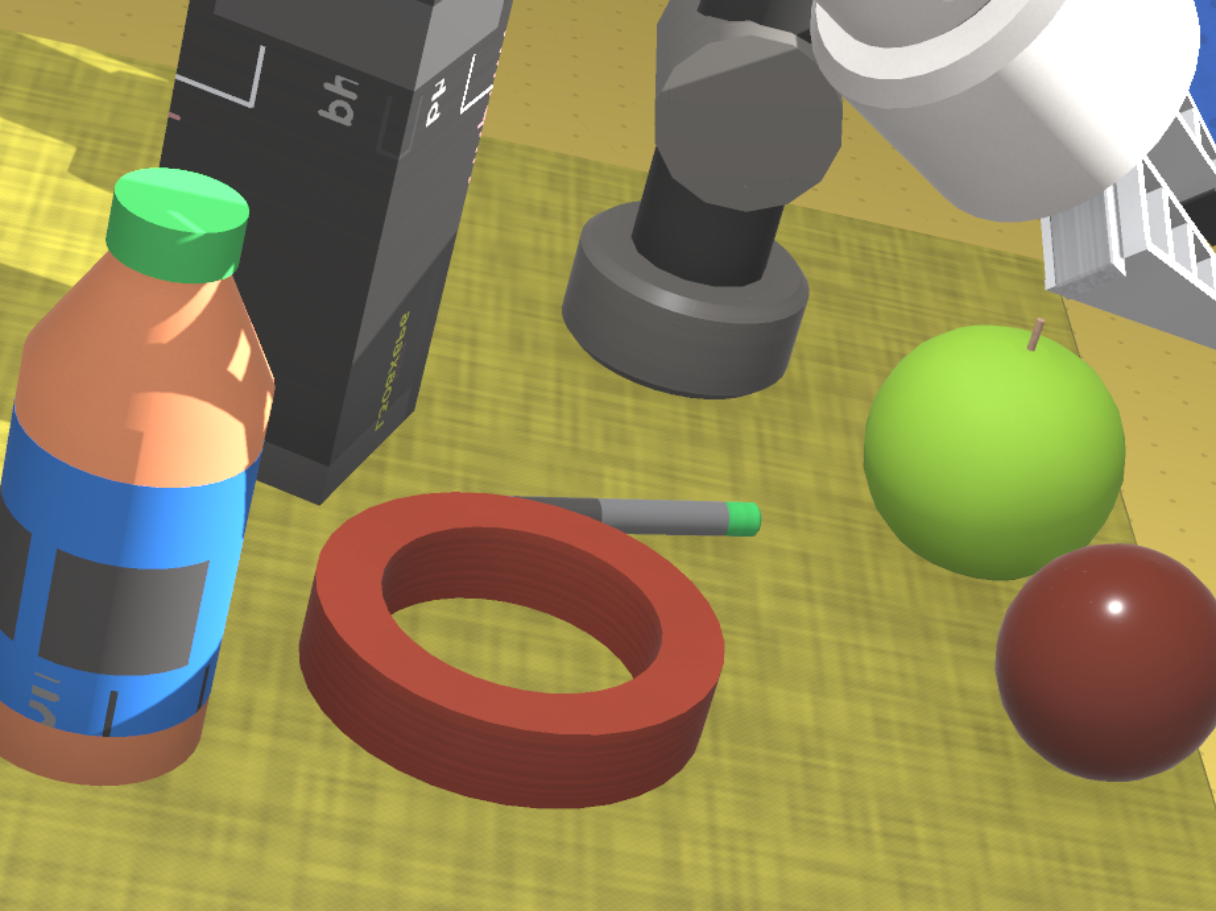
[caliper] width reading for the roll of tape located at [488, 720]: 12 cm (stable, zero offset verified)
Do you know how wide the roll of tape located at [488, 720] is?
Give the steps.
Physical size ≈ 12.0 cm (from the question)
Answer: 12.0 cm
